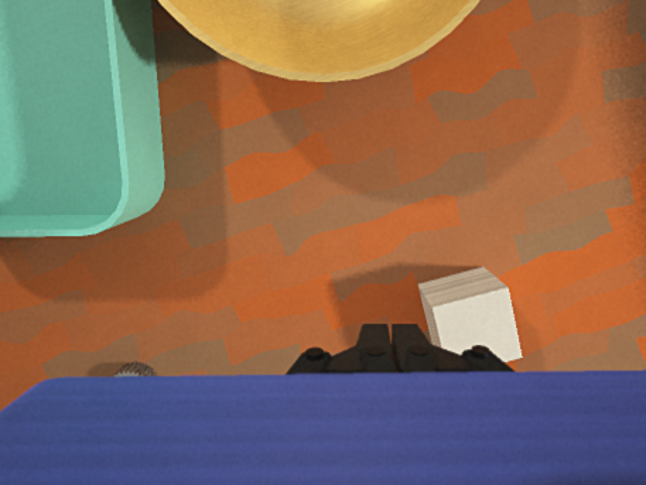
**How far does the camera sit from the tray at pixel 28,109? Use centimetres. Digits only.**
23.7

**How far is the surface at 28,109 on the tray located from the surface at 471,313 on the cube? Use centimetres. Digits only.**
23.6

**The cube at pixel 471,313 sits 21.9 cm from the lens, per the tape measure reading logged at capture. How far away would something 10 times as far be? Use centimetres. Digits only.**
219

